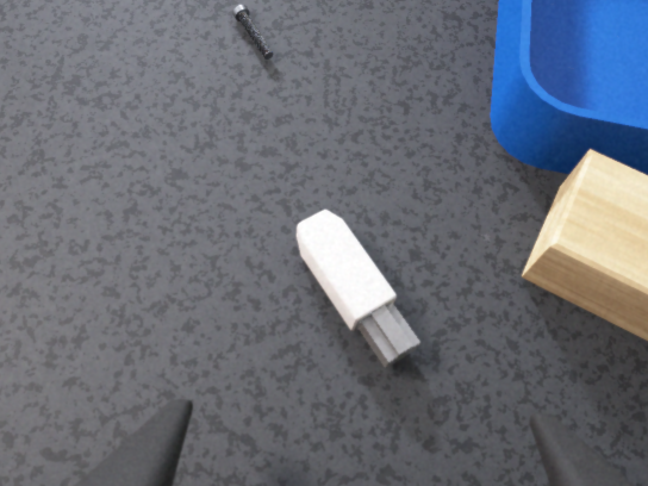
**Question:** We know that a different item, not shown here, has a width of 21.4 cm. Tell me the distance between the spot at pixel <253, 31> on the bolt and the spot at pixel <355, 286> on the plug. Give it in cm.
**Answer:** Around 11.4 cm.

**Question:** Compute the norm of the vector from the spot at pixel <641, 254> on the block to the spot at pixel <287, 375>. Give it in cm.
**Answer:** It's about 11.1 cm.

